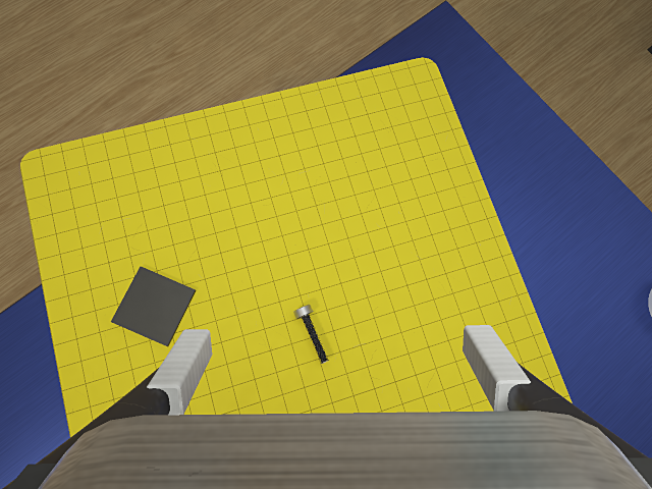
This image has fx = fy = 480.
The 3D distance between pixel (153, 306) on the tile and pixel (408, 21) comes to 1.3 m.
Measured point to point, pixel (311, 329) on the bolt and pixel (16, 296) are 1.06 m apart.
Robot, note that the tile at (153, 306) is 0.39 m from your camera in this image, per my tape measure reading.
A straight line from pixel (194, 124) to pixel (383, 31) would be 1.12 m long.
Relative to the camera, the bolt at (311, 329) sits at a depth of 0.39 m.
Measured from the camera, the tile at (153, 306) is 0.39 m away.
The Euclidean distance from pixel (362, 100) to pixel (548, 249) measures 0.22 m.
